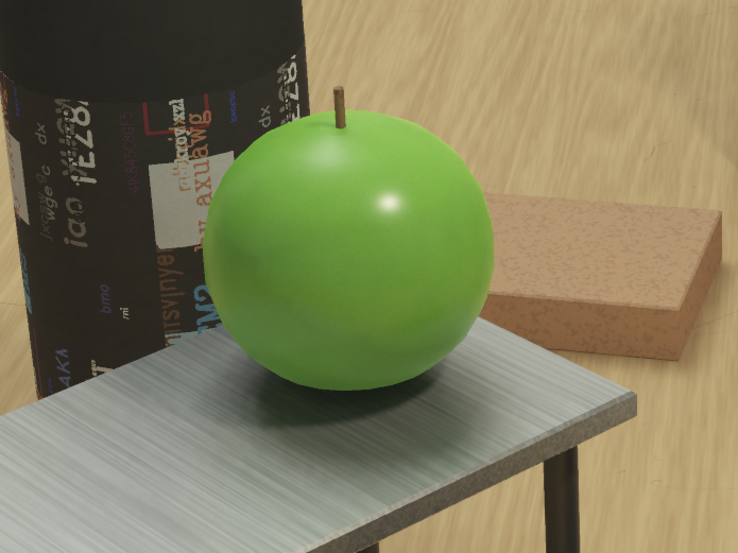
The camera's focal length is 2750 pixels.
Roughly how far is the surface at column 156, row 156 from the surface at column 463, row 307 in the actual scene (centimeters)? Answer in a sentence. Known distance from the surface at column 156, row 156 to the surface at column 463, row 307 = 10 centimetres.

I get 10 centimetres.

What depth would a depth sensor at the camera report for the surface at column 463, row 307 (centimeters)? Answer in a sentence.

It's 52 centimetres away.

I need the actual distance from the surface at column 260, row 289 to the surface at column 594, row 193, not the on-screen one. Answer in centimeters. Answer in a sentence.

It comes to 32.1 centimetres.

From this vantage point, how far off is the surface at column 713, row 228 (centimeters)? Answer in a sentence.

The camera is 75.8 centimetres from the surface at column 713, row 228.

